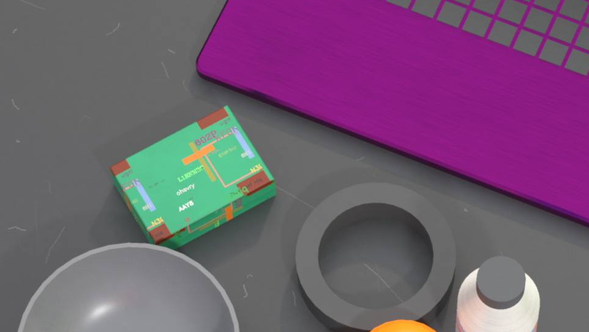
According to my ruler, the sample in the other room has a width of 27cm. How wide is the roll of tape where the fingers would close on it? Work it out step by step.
Distance ≈ 151.5 cm
Opposite edges: (298, 278), (453, 239)
Span in pixels = √((453 - 298)² + (278 - 239)²) = 160 px
Focal length ≈ 2310 px
Actual span = distance · span in pixels / focal length = 151.5 · 160 / 2310 = 10.5 cm
